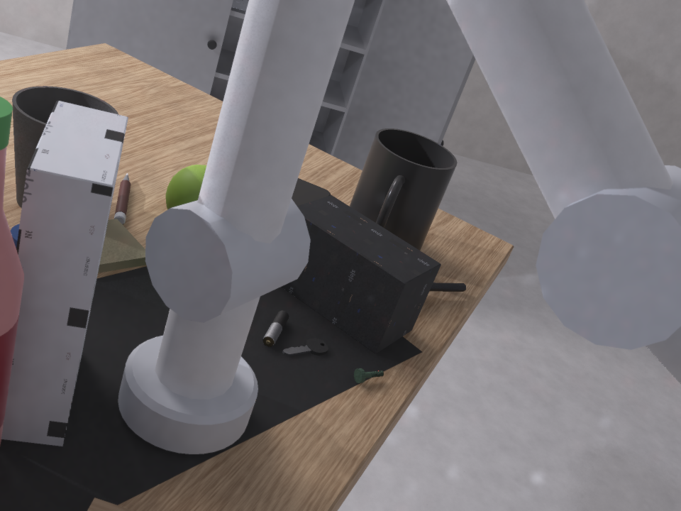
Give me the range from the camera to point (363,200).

about 84.2 centimetres

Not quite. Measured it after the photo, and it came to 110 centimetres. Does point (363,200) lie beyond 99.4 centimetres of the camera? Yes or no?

yes

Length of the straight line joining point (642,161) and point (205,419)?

about 41 centimetres

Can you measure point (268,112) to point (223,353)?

about 22 centimetres

